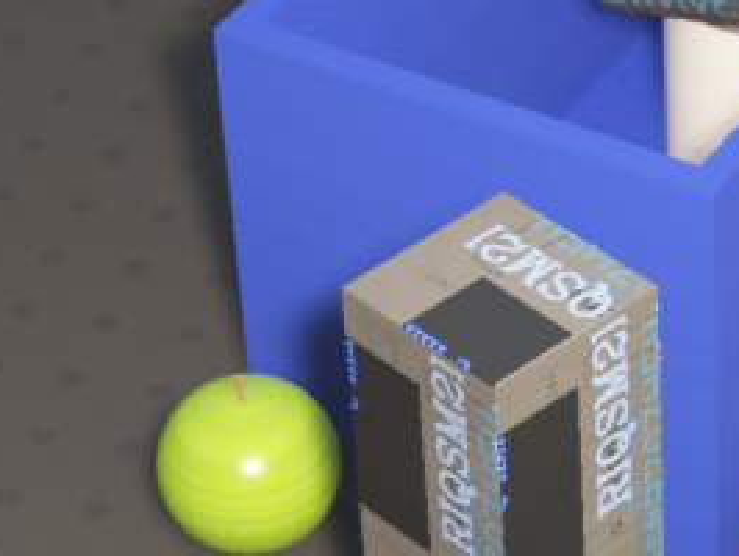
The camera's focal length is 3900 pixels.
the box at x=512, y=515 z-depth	119.3 cm
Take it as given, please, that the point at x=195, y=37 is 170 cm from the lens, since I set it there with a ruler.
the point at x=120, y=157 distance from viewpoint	163.4 cm
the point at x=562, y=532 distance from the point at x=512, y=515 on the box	2.9 cm
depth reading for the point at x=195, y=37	170 cm
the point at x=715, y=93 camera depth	155 cm
